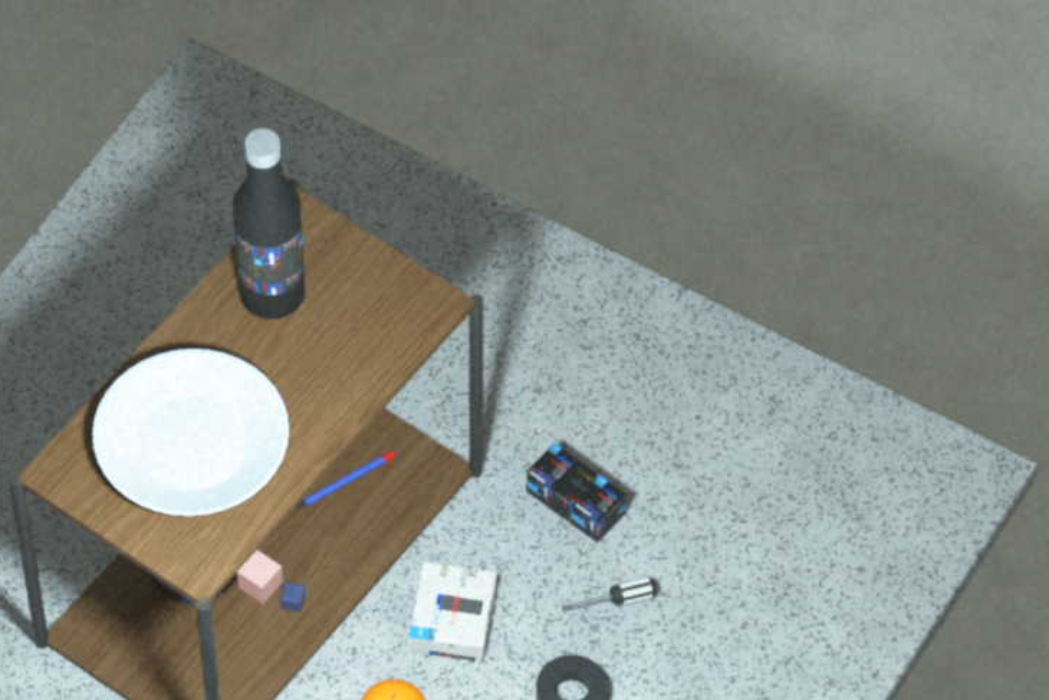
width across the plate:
0.6 feet
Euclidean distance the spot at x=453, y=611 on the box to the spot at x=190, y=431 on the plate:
1.2 feet
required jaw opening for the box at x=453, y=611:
0.2 feet
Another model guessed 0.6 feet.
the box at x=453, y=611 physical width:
0.2 feet
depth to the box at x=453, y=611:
14.2 feet
